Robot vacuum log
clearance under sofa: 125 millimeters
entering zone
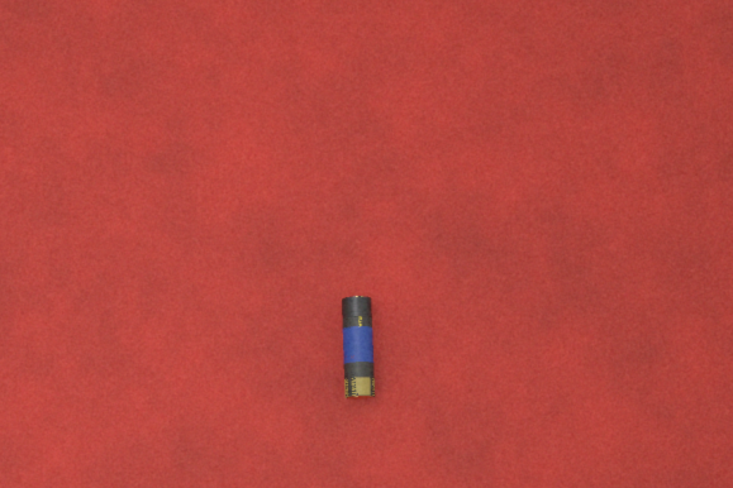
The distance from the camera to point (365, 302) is 1199 millimeters.
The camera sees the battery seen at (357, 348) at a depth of 1191 millimeters.
